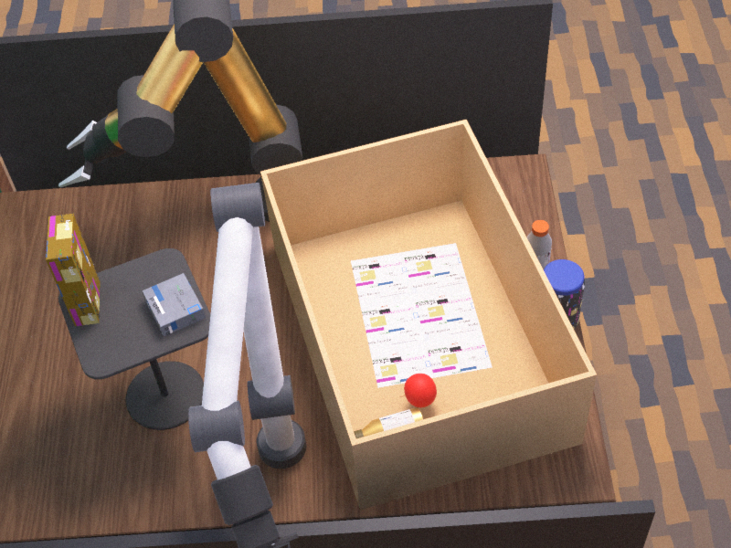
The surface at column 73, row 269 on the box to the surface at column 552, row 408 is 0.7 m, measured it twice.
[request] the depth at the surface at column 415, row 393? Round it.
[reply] About 1.7 m
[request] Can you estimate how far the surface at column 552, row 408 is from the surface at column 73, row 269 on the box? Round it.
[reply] 0.7 m
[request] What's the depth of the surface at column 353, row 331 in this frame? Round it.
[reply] About 1.9 m
